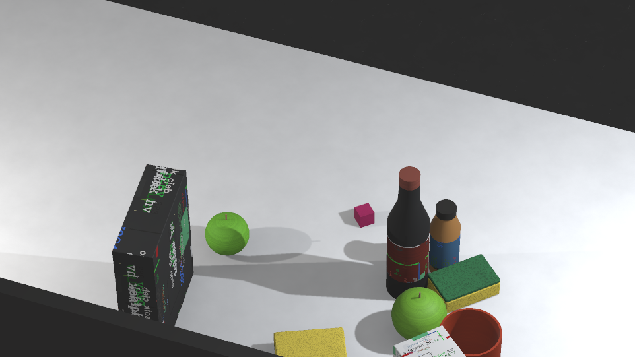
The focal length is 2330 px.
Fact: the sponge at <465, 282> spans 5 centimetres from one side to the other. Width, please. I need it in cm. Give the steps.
True size ≈ 5.0 cm (given)
So the width is 5.0 cm.
